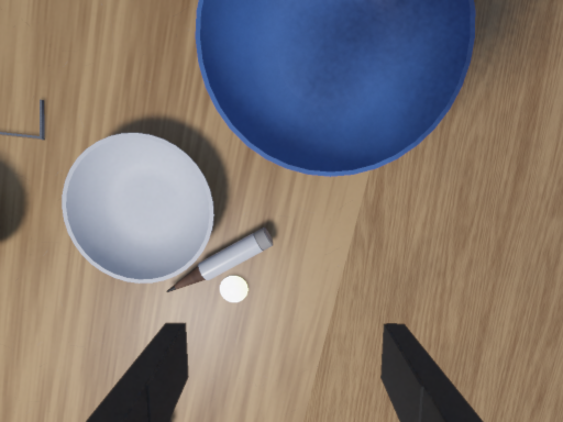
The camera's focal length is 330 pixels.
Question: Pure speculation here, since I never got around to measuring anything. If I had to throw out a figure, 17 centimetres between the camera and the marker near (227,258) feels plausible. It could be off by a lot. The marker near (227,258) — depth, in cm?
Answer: 25.5 centimetres

